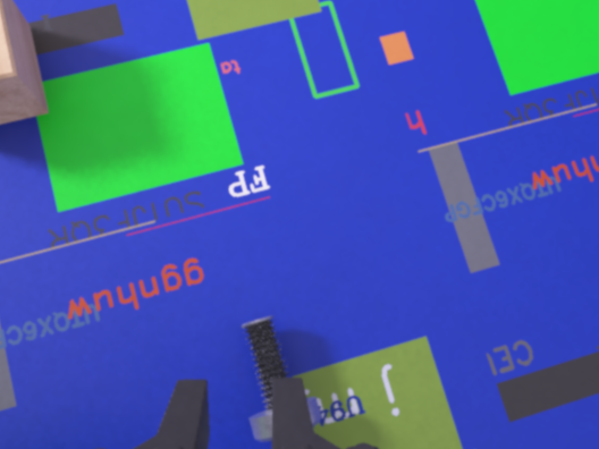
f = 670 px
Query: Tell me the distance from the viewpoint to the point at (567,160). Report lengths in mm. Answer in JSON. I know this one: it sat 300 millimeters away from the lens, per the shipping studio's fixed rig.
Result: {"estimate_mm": 300}
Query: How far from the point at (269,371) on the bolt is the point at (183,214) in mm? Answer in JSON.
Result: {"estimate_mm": 75}
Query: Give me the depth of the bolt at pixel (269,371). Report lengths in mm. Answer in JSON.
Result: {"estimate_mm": 257}
